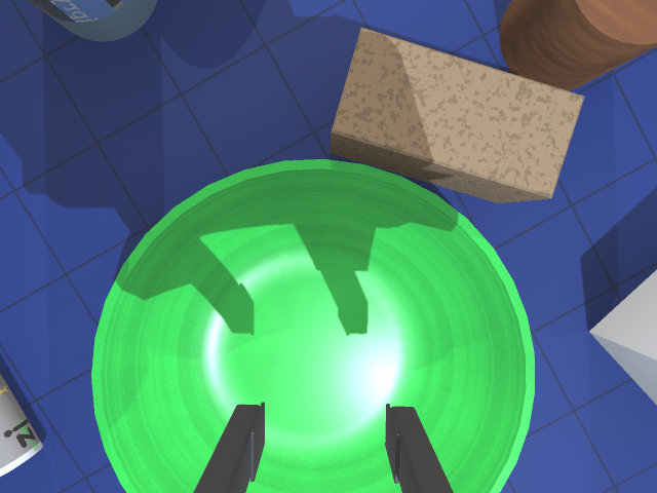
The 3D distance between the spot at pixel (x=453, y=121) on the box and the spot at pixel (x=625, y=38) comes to 5.1 cm.
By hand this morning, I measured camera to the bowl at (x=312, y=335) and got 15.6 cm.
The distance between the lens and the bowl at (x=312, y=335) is 15.6 cm.
